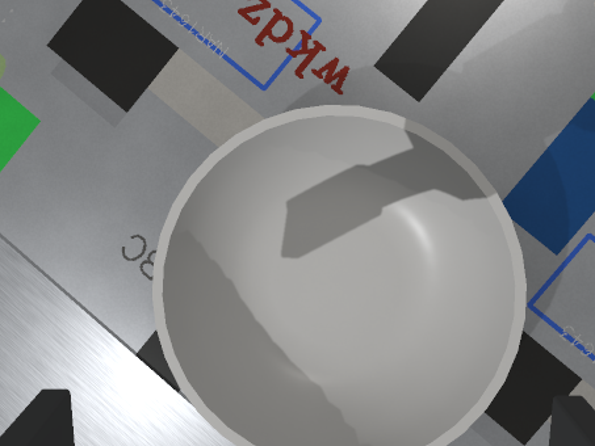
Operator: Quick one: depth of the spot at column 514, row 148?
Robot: Around 0.186 meters.
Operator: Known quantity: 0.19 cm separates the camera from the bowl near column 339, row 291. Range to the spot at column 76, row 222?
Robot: Around 0.197 meters.
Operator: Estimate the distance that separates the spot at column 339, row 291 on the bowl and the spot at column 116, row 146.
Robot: Around 0.088 meters.
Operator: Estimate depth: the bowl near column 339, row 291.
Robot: I think there's been a mix-up: it looks like 0.187 meters, not 0.19 cm.
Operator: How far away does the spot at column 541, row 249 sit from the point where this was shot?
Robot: Around 0.186 meters.
